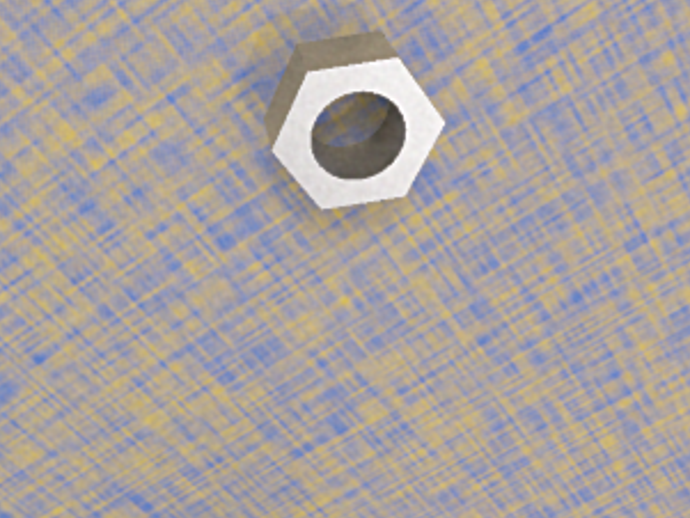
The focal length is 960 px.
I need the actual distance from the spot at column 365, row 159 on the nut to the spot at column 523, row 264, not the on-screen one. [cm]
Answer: 7 cm
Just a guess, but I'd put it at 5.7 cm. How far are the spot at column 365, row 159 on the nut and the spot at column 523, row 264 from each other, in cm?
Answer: 7 cm
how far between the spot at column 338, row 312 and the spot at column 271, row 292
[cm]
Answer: 2.3 cm
